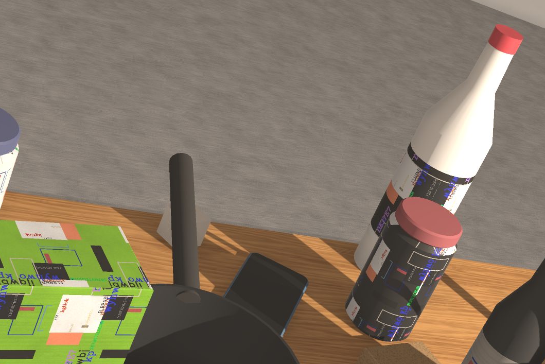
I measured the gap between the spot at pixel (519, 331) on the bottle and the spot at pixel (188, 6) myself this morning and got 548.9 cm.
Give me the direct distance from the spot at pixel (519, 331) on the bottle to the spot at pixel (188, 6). 548.9 cm
